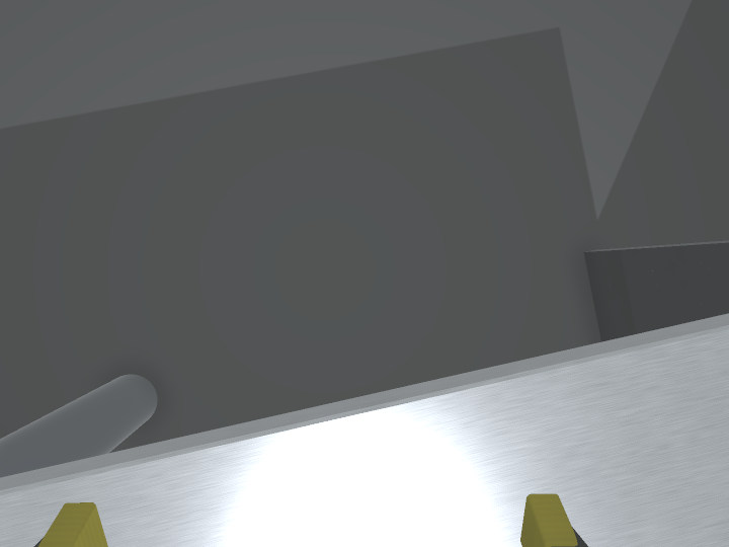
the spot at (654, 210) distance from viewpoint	999 mm
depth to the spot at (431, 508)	285 mm
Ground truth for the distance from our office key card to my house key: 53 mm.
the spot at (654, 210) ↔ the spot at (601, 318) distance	228 mm
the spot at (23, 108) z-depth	916 mm
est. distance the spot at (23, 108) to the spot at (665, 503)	1050 mm
